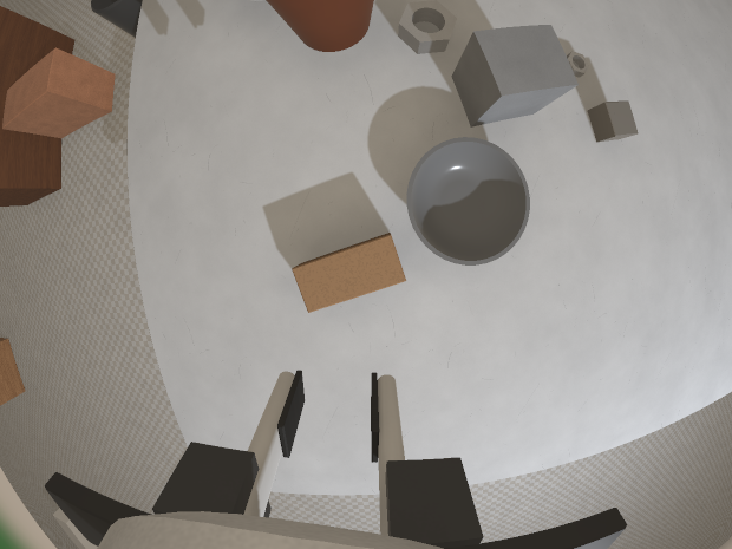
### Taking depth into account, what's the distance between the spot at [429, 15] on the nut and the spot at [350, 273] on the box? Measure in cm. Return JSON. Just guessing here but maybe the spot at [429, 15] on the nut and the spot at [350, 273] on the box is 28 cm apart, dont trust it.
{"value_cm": 20.7}

